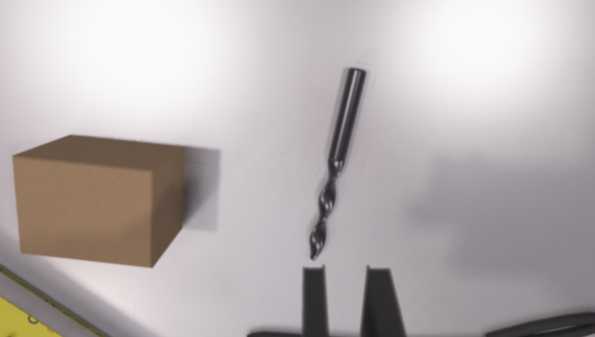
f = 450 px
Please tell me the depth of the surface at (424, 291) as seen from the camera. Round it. 27 centimetres
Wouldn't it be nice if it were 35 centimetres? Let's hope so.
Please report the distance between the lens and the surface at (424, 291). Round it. 27 centimetres
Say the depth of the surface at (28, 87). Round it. 25 centimetres
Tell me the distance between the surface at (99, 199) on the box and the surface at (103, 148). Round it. 3 centimetres
